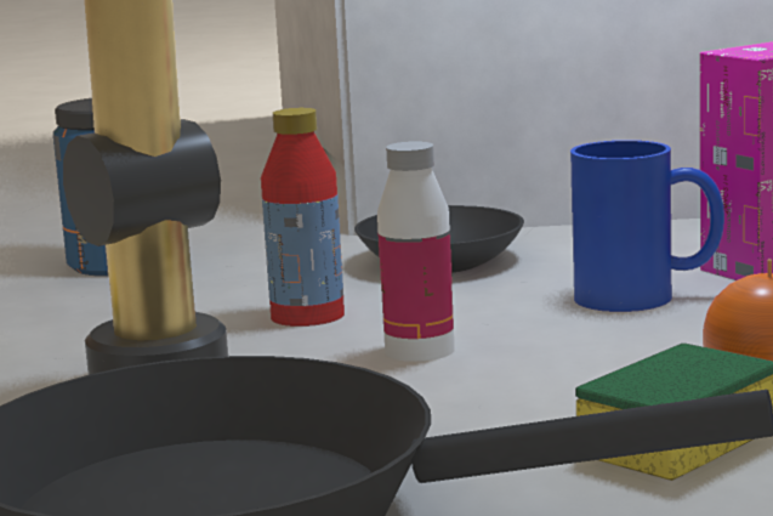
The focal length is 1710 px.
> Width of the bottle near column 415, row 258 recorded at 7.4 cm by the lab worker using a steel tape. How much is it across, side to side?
7.4 cm
